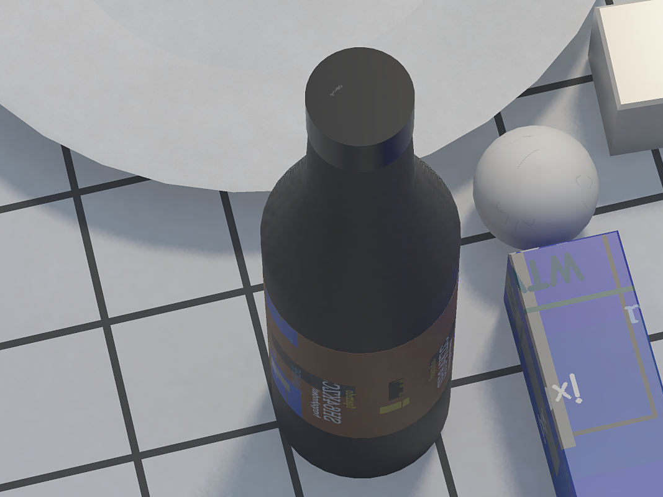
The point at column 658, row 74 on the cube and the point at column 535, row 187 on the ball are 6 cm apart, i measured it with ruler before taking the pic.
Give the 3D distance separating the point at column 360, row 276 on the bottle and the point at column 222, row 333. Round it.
Straight line: 17 cm.
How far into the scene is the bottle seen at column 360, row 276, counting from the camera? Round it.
Depth: 94 cm.
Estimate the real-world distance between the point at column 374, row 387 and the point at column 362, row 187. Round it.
It comes to 12 cm.
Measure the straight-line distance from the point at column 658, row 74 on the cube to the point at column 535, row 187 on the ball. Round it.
It's 6 cm.
